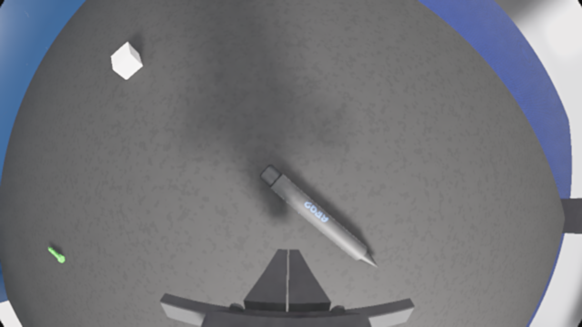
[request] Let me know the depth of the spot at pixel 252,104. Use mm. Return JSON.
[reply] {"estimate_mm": 132}
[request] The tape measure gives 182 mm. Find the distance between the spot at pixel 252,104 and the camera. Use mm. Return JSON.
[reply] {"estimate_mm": 182}
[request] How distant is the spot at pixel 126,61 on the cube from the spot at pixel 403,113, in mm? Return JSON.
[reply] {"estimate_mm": 314}
